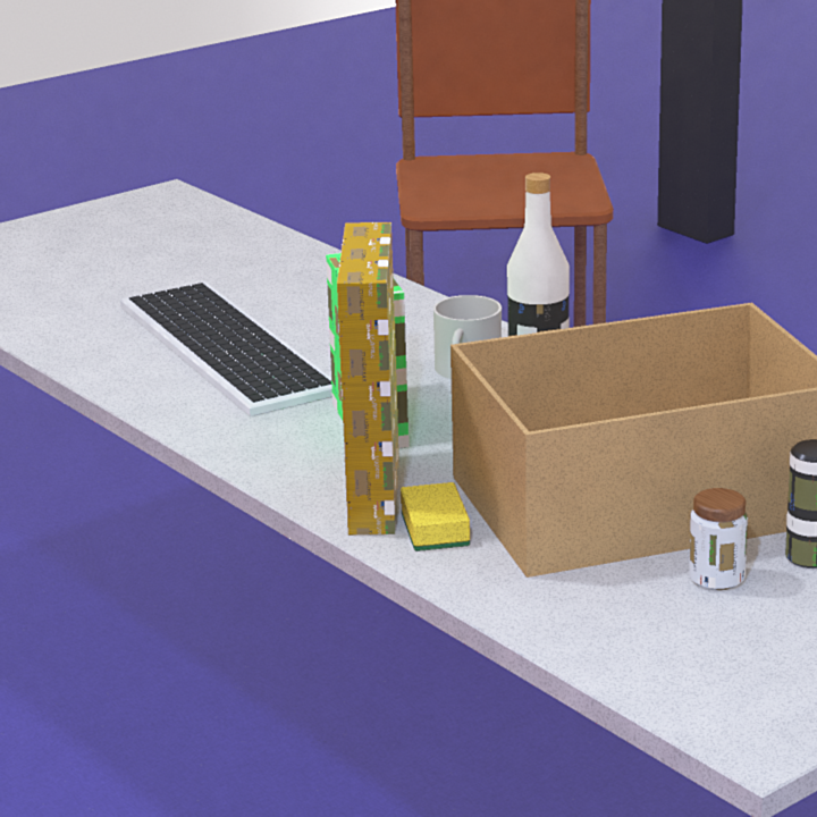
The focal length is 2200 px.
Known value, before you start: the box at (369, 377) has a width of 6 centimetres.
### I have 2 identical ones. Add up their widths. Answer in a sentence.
That comes to 12 centimetres.

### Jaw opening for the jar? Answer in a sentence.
For the jar, the width is 6 centimetres.

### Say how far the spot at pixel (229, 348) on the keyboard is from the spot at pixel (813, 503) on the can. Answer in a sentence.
The Euclidean distance from the spot at pixel (229, 348) on the keyboard to the spot at pixel (813, 503) on the can measures 95 centimetres.

